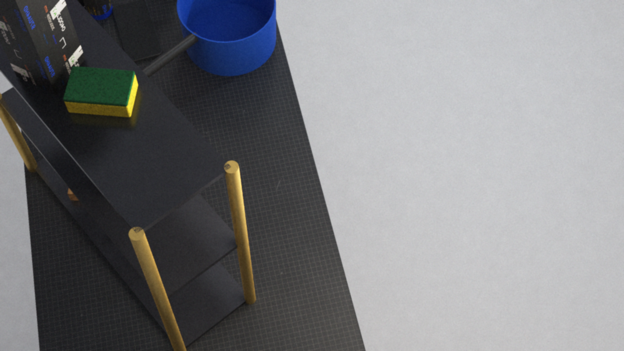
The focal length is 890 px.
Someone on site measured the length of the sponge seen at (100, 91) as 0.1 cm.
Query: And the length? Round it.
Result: Roughly 0.1 m. The 0.1 cm figure must have the wrong number or unit.
